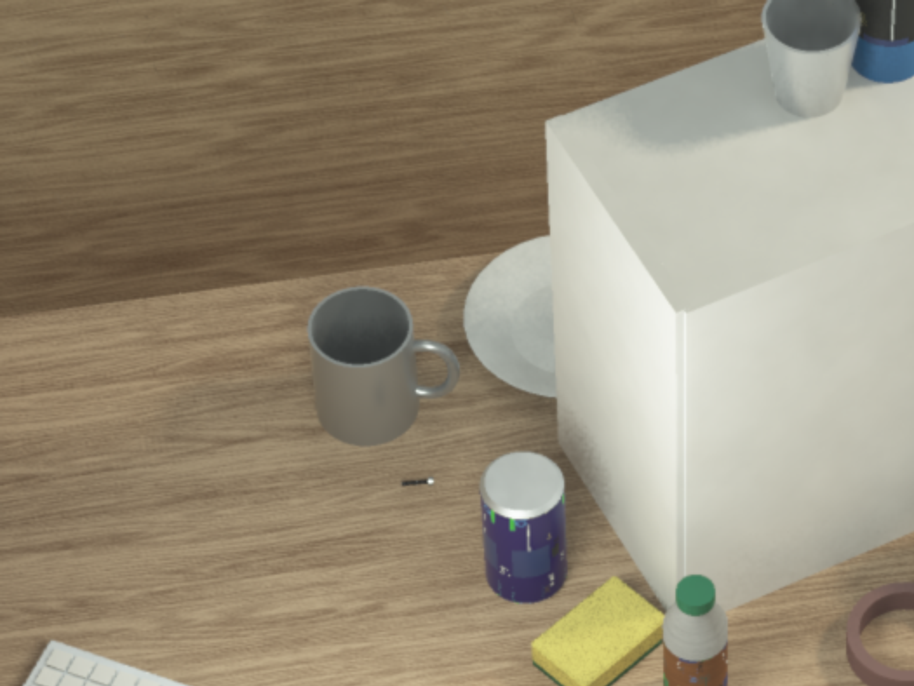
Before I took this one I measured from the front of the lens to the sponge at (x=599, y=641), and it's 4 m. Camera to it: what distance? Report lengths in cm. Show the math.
Distance = 400.0 cm (your figure)
There's nothing to calculate: the depth is 400.0 cm.
